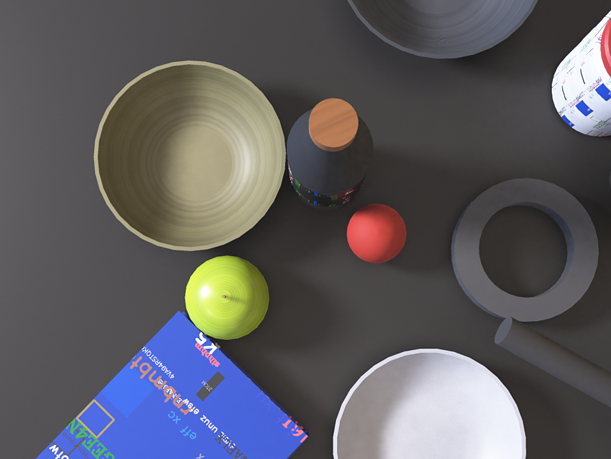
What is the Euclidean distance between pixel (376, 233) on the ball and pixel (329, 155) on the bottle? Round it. I'd say 16cm.
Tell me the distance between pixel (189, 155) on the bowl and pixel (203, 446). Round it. Approximately 23cm.
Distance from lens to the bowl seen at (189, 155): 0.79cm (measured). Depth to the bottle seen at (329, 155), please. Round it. That's 69cm.
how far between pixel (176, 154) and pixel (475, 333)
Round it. roughly 28cm
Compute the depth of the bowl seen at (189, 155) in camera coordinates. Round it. 0.79cm can't be right. It looks like about 88cm.
